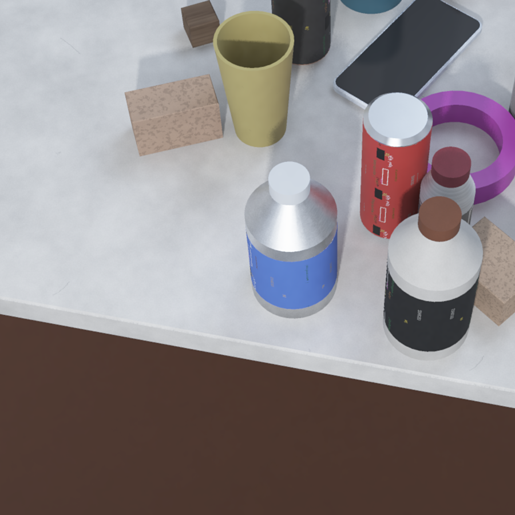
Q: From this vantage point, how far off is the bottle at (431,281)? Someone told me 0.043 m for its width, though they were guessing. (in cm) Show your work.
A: Actual size: about 6.7 cm
Opposite edges: (386, 274), (477, 282)
Size in the image = sqrt((477 - 386)^2 + (282 - 274)^2) = 91 px
Focal length: about 1200 px
Distance from the camera = focal length * actual size / size in the image = 1200 * 6.7 / 91 = 88.4 cm
